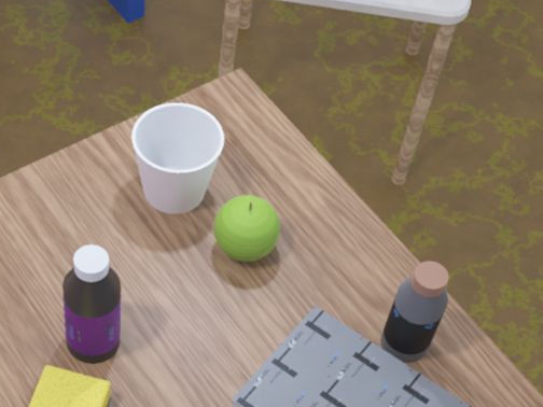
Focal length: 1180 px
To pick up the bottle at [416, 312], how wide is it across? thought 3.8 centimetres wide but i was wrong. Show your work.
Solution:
Depth ≈ 106.3 cm
Endpoints: (394, 302), (440, 320)
Apparent span = √((440 - 394)² + (320 - 302)²) = 49 px
Physical span = depth · apparent span / focal length = 106.3 · 49 / 1180 = 4.4 cm
